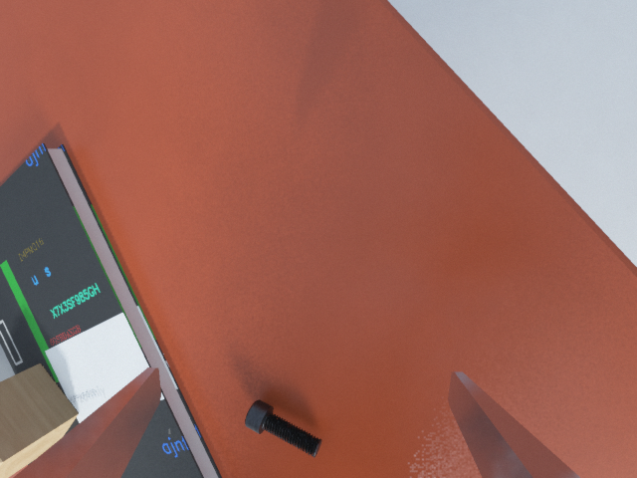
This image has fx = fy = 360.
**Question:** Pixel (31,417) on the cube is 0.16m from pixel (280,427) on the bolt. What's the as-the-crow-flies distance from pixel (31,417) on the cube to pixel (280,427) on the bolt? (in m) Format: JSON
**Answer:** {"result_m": 0.16}

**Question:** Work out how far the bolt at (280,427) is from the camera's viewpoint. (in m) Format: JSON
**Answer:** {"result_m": 0.17}

